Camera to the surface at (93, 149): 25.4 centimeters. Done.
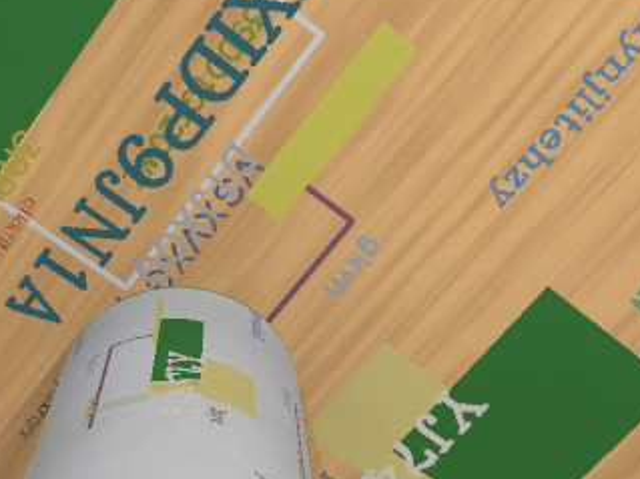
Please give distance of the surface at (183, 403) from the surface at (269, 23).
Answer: Around 9.9 centimeters.
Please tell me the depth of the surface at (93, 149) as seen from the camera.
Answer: 25.4 centimeters.
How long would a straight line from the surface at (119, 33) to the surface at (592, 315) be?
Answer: Around 14.7 centimeters.
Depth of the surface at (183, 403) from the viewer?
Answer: Around 20.1 centimeters.
